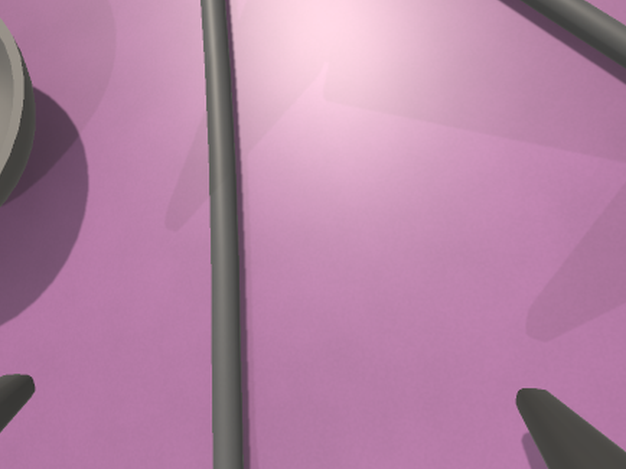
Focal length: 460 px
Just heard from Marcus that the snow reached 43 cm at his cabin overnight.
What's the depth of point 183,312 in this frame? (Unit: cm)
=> 11.9
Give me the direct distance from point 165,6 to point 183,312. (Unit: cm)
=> 9.2
